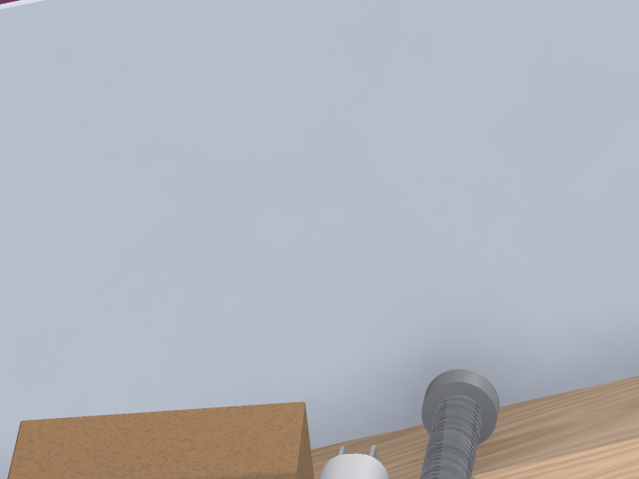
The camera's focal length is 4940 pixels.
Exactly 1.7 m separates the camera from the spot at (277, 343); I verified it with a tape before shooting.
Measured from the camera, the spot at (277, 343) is 1.7 m away.
